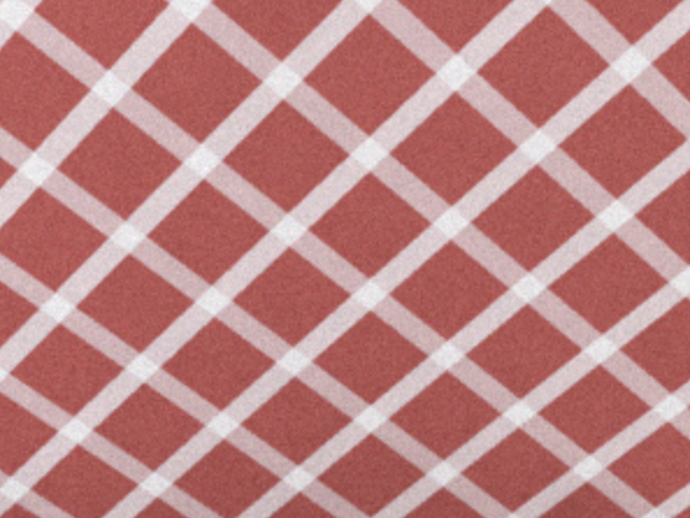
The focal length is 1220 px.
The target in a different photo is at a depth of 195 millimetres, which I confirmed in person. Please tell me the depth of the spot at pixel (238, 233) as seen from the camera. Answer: roughly 122 millimetres
